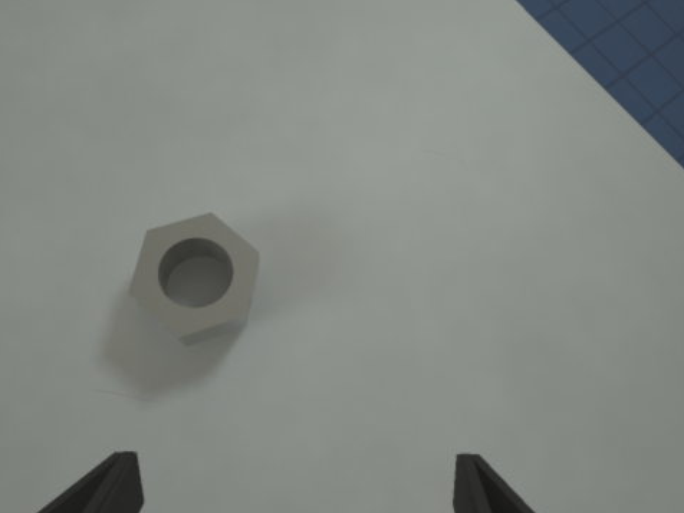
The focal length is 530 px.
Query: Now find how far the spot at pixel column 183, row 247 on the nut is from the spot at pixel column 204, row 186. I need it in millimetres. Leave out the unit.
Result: 34
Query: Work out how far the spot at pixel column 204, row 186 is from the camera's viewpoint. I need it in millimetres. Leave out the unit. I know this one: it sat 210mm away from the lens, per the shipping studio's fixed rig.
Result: 210
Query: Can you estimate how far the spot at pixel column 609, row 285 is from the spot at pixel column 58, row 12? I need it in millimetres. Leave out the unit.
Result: 260
